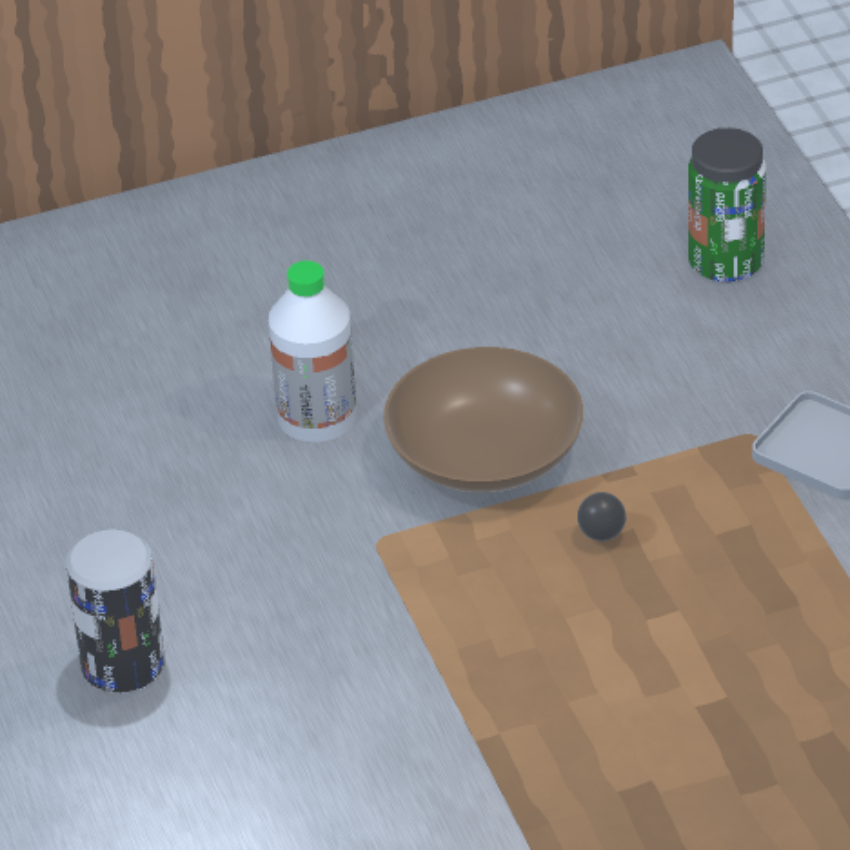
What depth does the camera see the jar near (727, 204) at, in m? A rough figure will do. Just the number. 3.4
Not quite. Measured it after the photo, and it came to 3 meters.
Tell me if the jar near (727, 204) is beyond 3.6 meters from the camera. No
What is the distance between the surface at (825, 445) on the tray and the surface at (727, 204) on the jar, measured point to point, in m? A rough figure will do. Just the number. 0.2
